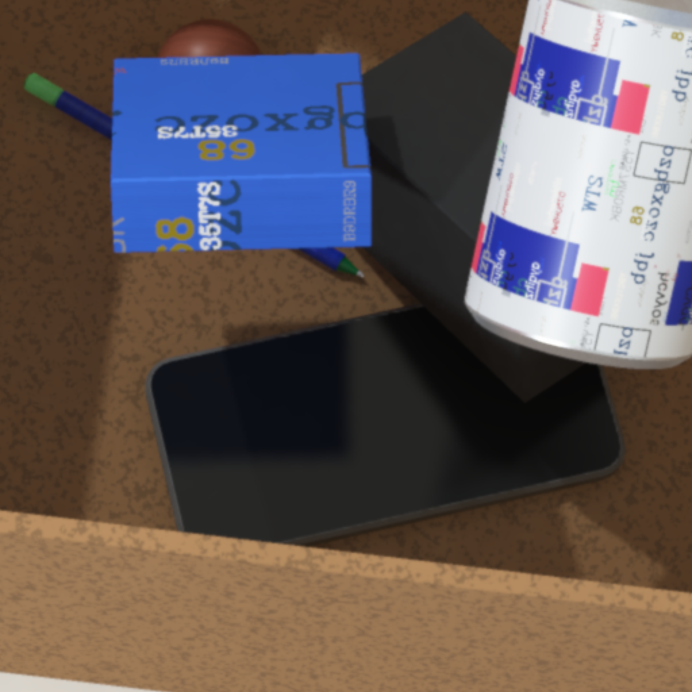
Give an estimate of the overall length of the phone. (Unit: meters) 0.158 m.
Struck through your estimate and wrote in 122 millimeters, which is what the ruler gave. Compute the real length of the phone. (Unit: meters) 0.122 m.
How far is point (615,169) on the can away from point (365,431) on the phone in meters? 0.149 m.
